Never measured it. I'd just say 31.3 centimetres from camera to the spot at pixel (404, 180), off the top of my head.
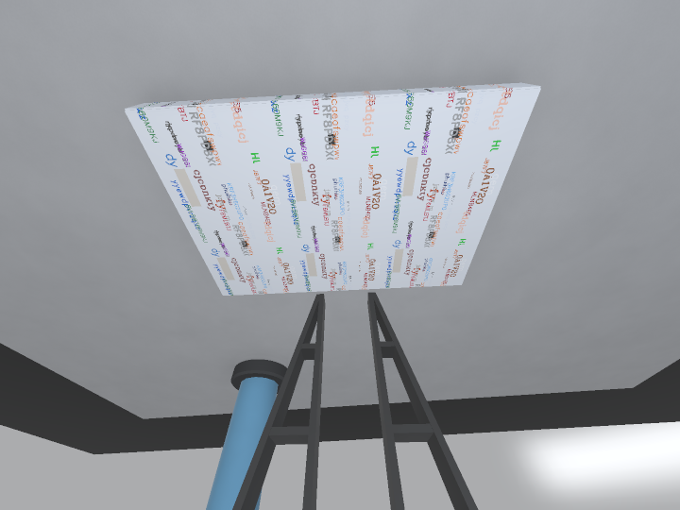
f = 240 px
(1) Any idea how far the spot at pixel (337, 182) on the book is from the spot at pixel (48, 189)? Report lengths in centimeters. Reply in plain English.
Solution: The direct distance between the spot at pixel (337, 182) on the book and the spot at pixel (48, 189) works out to 23.1 centimetres.
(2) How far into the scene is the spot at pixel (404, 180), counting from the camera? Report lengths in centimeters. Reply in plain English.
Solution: The spot at pixel (404, 180) has a depth from the camera of 17.5 centimetres.
